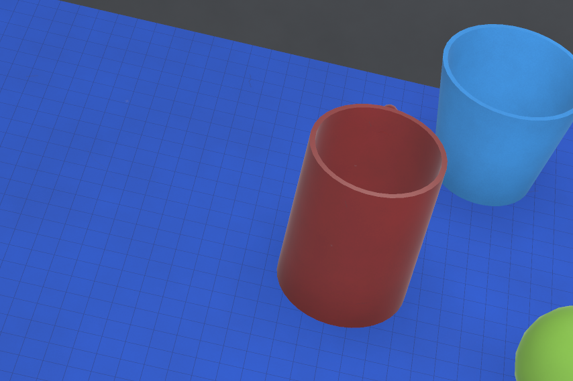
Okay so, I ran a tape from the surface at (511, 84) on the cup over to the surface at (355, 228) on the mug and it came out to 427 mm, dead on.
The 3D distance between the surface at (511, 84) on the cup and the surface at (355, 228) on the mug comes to 427 mm.
